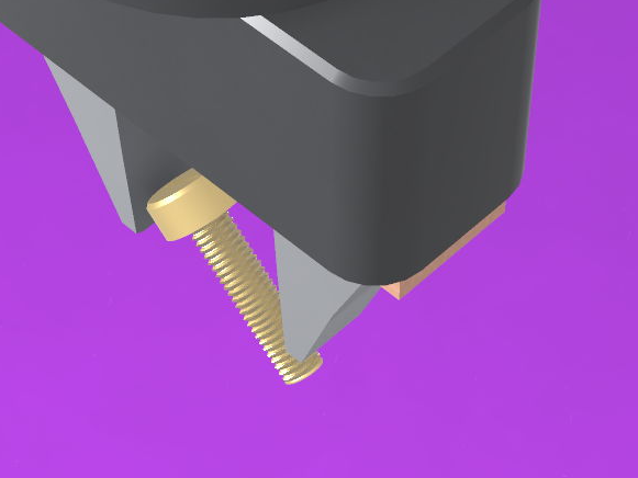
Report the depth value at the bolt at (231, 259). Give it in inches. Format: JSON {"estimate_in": 15.6}
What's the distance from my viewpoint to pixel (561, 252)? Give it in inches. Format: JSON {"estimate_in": 71.8}
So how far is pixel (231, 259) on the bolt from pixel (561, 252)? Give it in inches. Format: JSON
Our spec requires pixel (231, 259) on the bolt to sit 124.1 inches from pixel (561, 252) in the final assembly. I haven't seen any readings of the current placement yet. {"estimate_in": 56.7}
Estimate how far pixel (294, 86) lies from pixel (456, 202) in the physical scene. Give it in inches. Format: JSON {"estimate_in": 1.3}
